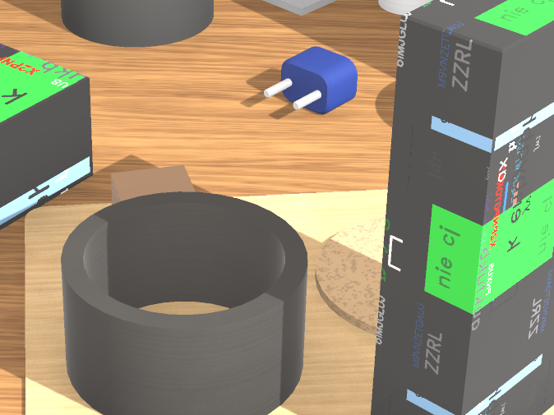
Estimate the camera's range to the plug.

76.5 centimetres

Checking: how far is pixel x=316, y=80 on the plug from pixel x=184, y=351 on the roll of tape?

25.9 centimetres

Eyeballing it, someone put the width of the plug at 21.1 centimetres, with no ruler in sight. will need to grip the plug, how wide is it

3.9 centimetres

